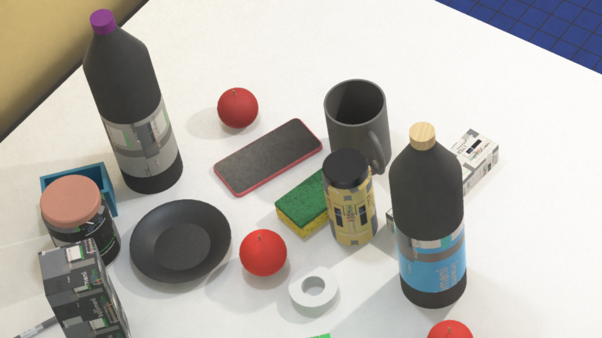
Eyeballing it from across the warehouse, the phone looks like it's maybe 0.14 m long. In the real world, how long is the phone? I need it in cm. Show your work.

Distance from the camera ~ 198.2 cm
Edge pixels: (223, 183), (311, 131)
Apparent span = sqrt((311 - 223)**2 + (183 - 131)**2) = 102 px
Focal length ~ 1390 px
True span = distance from the camera * apparent span / focal length = 198.2 * 102 / 1390 = 14.5 cm
